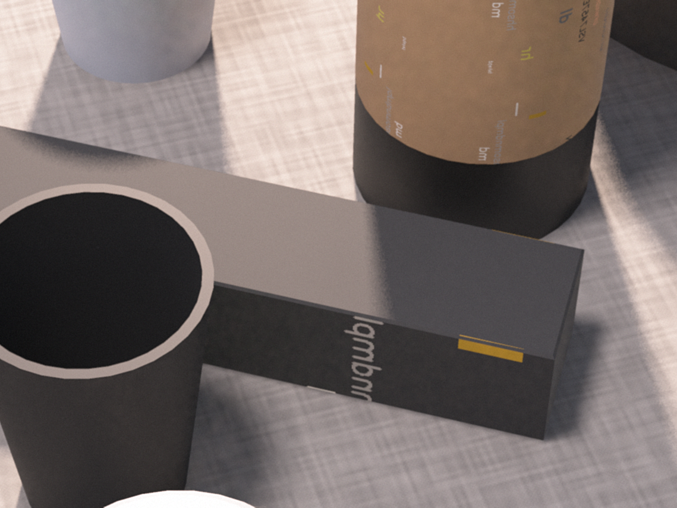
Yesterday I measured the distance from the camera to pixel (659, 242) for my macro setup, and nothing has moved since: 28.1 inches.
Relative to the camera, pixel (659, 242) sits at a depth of 28.1 inches.
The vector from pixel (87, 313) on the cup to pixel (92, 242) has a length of 1 inch.
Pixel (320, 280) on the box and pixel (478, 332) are 1.9 inches apart.
